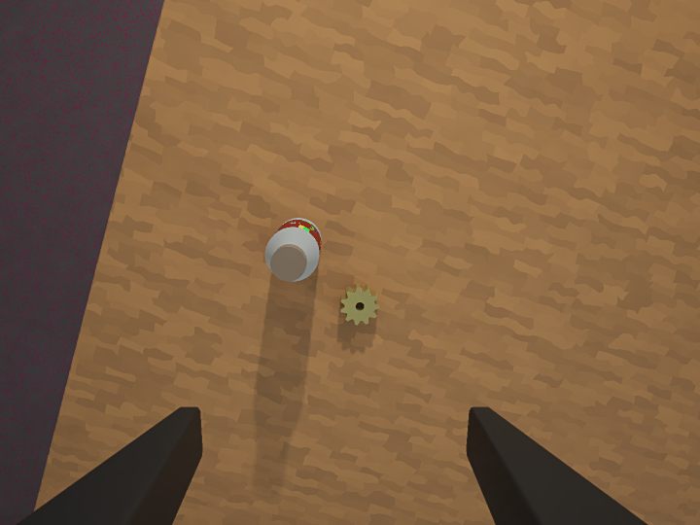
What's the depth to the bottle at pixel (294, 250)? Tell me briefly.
392 mm from the camera.
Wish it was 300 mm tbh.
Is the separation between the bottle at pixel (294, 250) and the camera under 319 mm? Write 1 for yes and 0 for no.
0
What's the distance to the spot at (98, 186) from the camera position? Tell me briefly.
The spot at (98, 186) sits about 1080 mm away.
